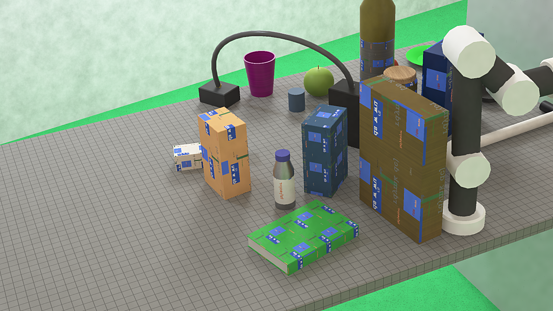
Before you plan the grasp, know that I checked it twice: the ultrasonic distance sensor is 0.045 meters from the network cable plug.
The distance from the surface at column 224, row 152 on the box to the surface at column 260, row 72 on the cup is 0.5 meters.
